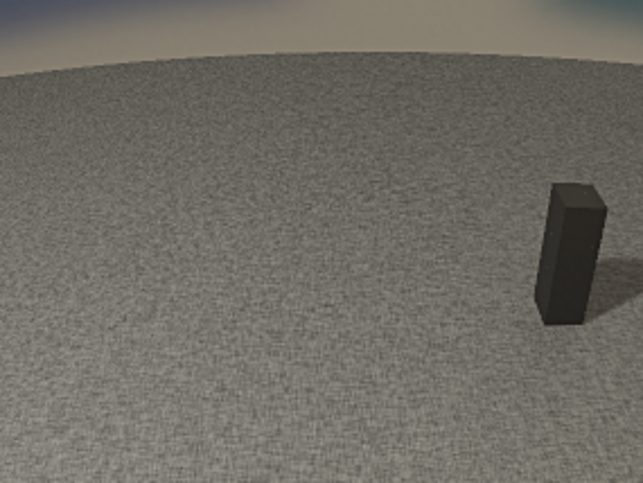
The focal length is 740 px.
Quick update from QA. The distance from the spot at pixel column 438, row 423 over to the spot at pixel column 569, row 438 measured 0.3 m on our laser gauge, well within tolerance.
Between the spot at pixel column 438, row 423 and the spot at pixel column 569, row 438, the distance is 0.3 m.
